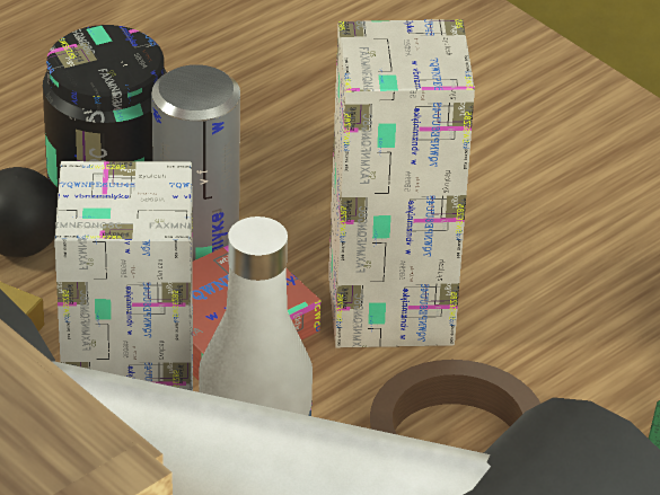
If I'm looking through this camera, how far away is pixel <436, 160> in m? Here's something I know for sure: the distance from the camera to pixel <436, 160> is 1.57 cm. About 1.57 m, going by the photo. Is 1.57 cm a typo?
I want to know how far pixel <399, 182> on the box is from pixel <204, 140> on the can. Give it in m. I'd say 0.13 m.
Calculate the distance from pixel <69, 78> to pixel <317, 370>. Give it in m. That's roughly 0.24 m.
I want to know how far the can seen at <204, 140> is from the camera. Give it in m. 1.63 m or so.
